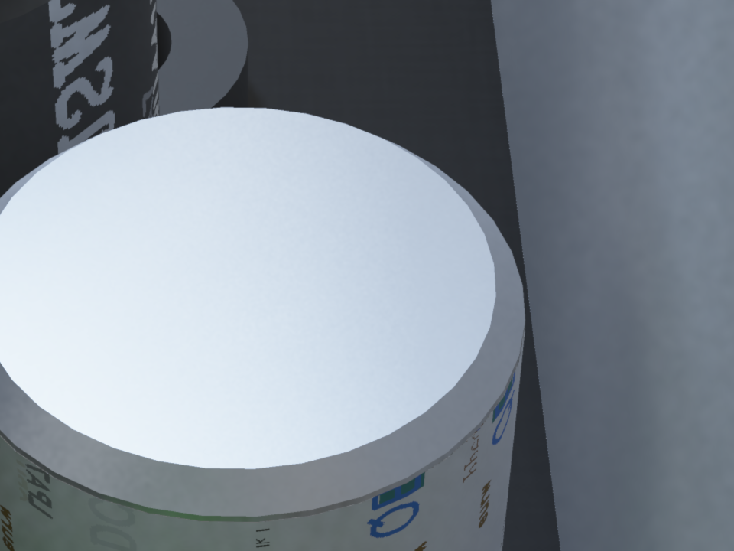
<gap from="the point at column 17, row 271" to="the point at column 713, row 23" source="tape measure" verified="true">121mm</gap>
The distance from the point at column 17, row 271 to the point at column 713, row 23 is 121mm.
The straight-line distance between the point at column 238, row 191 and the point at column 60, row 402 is 56mm.
